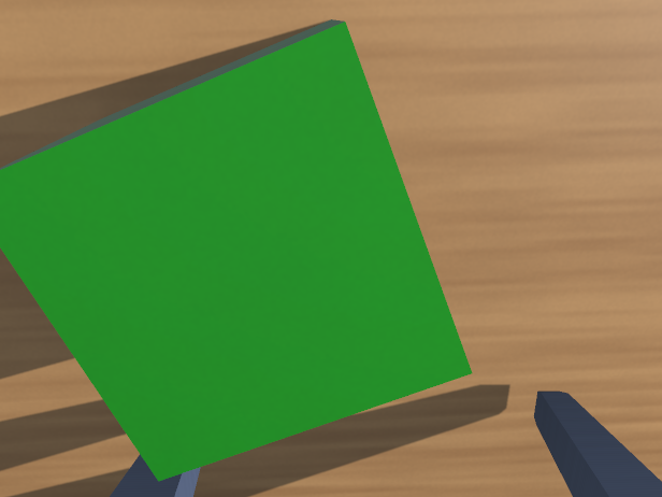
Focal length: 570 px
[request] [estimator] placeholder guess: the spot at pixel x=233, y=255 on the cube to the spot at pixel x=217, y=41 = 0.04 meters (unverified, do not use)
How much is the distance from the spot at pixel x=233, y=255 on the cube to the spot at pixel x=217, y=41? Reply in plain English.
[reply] Approximately 0.05 meters.
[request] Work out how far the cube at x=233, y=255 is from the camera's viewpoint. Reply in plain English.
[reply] The cube at x=233, y=255 sits about 0.06 meters away.
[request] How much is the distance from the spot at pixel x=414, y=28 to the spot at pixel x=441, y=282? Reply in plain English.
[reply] About 0.05 meters.
